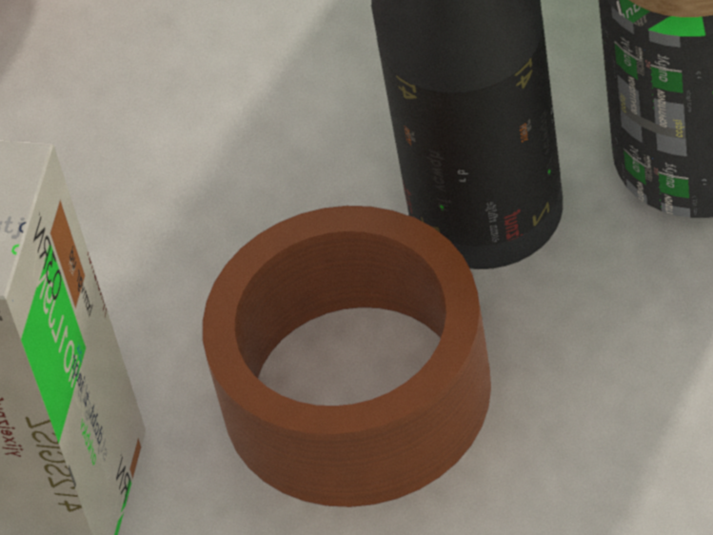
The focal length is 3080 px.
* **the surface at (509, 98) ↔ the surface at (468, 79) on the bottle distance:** 0.9 inches
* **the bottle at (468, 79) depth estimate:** 42.2 inches
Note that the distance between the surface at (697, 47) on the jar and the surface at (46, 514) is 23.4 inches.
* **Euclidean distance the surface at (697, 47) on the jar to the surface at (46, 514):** 23.4 inches
